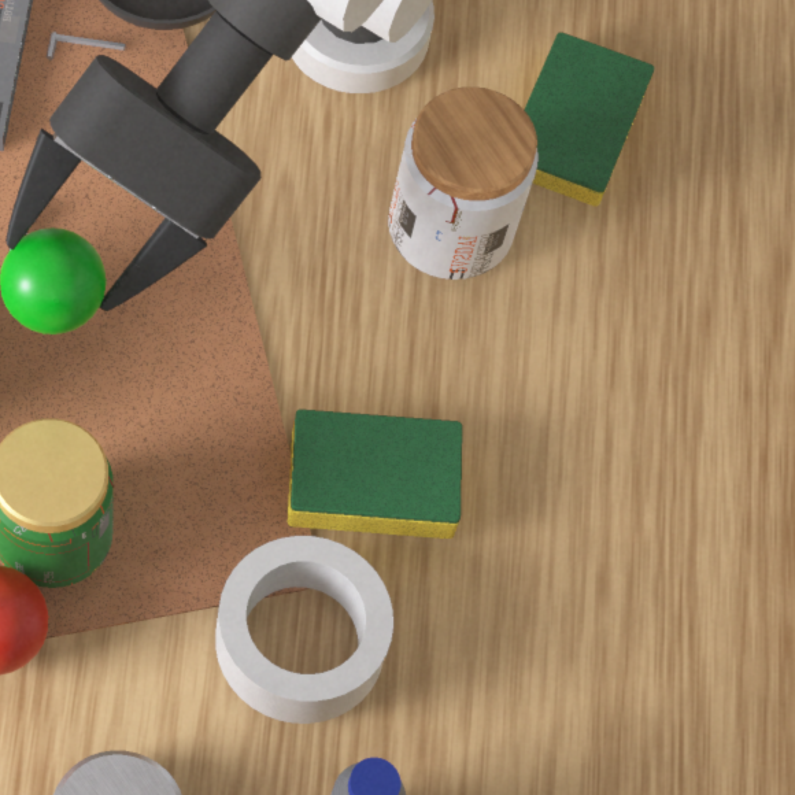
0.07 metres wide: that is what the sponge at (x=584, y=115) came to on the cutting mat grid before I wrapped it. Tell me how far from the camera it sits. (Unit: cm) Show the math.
Physical span ≈ 7.0 cm (given)
Edges: (530, 98), (625, 137)
Apparent span = sqrt((625 - 530)^2 + (137 - 98)^2) = 103 px
Focal length ≈ 2320 px
Depth = focal length * physical span / apparent span = 2320 * 7.0 / 103 = 157.7 cm
